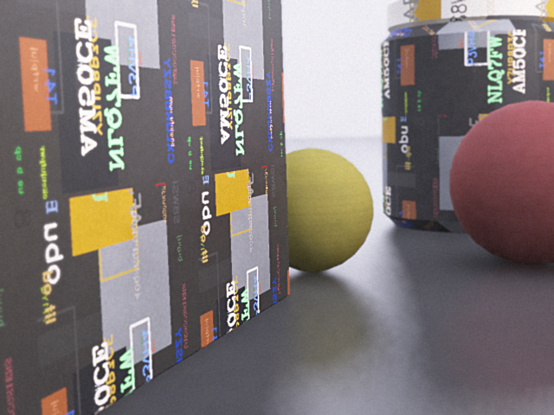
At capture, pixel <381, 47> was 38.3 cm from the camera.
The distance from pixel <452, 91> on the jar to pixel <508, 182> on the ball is 10.3 cm.
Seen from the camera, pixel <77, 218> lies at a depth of 13.8 cm.
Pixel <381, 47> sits 38.3 cm from the camera.
